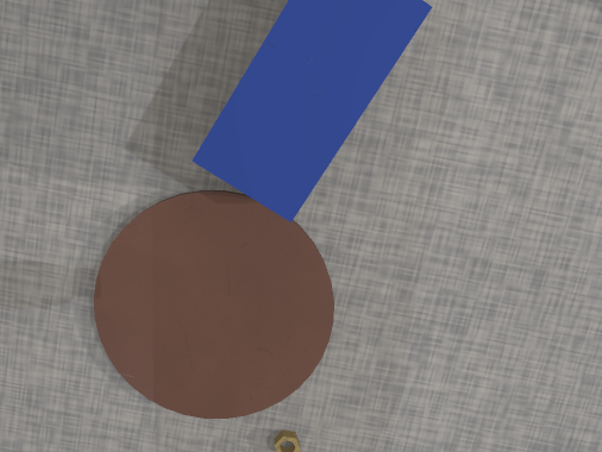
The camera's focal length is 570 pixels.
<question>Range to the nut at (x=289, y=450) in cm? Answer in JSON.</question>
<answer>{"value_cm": 24.1}</answer>
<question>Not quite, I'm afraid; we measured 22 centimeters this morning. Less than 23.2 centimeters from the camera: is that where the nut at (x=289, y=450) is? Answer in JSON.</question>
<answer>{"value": true}</answer>
